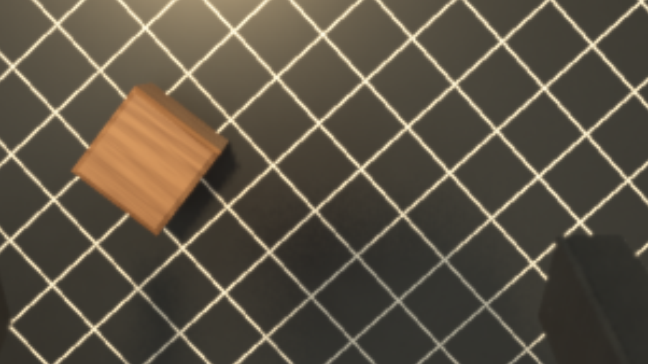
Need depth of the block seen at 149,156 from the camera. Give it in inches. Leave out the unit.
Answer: 6.7
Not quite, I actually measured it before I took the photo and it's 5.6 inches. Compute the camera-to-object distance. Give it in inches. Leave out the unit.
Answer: 5.6
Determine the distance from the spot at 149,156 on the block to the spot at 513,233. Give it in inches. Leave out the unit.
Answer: 3.2
